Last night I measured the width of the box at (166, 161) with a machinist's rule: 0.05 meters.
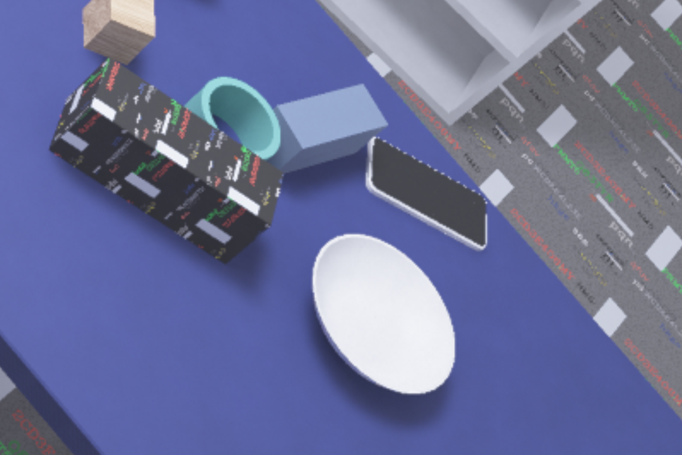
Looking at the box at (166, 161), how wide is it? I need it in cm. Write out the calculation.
True span = 5.0 cm (your figure)
Answer: 5.0 cm
